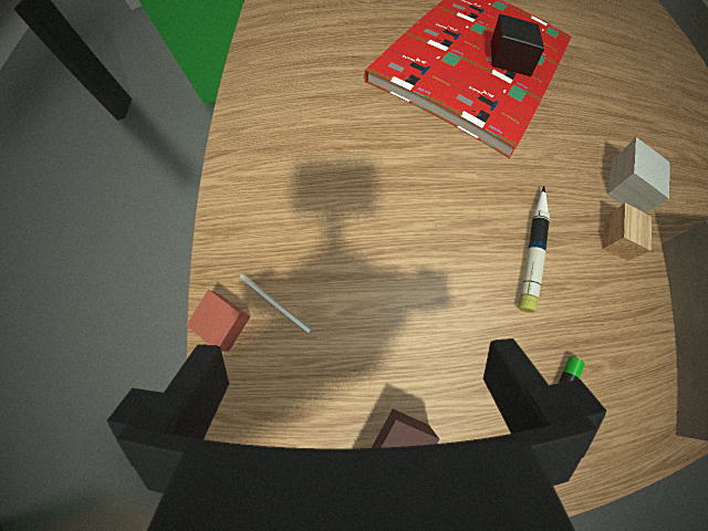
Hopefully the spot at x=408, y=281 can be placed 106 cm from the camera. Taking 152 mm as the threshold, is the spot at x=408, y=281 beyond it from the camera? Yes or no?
Yes.
